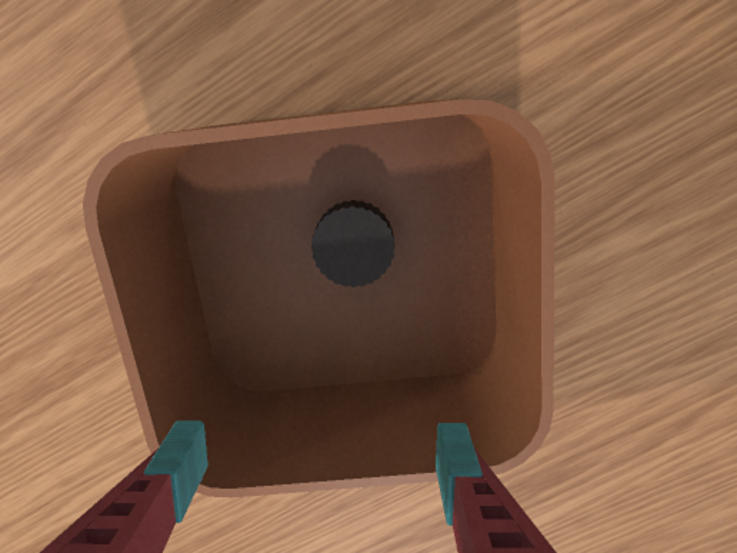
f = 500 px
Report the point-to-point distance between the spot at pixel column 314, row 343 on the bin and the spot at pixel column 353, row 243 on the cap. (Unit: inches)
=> 2.8 in
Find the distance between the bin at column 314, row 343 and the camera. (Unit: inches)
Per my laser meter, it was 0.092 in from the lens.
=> It looks closer to 11.4 in, so I'd double-check that 0.092 in.
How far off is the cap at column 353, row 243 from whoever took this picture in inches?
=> 9.8 in
